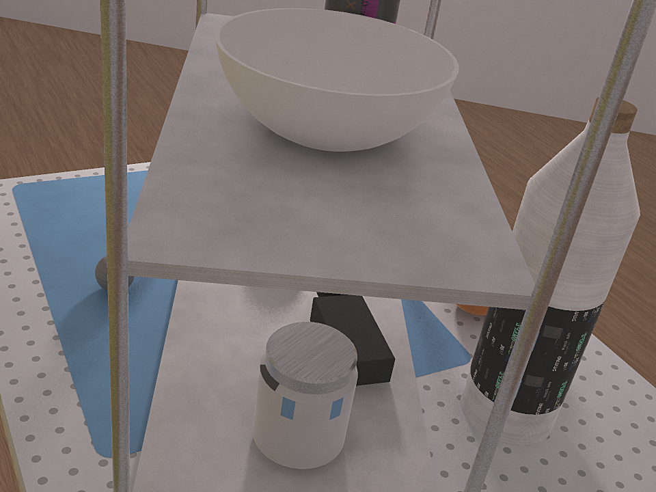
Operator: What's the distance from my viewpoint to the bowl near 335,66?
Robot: 645 millimetres
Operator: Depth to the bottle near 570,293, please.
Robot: 602 millimetres
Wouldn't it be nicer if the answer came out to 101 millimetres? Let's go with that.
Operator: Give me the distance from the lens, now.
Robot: 602 millimetres
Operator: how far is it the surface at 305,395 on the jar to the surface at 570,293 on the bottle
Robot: 220 millimetres
